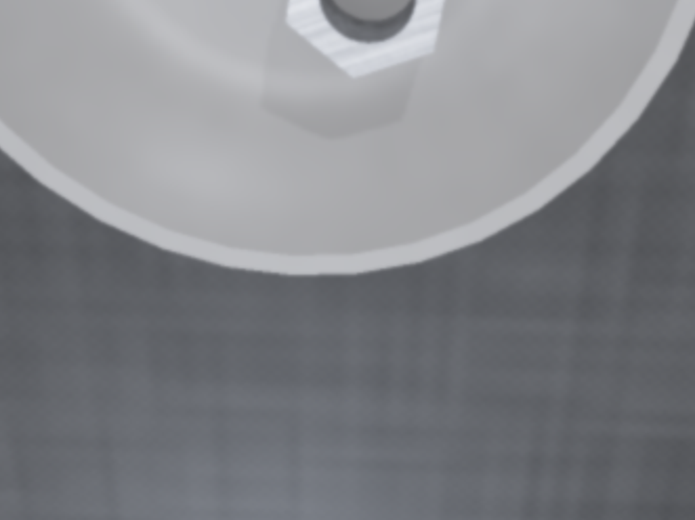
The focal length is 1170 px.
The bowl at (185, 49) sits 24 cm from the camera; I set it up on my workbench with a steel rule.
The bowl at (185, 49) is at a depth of 24 cm.
